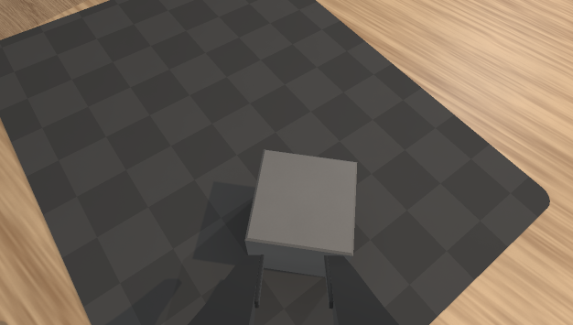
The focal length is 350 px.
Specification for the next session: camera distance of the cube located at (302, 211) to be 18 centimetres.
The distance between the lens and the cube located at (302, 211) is 19.8 centimetres.
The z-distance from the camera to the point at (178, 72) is 33 centimetres.
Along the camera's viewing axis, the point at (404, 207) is 26.7 centimetres out.
